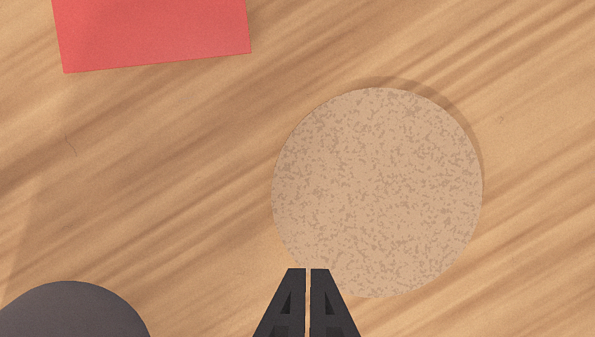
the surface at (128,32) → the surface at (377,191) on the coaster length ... 4.8 inches
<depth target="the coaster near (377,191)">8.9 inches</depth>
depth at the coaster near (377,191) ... 8.9 inches
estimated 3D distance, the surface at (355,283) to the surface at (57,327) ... 4.9 inches
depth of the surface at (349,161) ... 8.8 inches
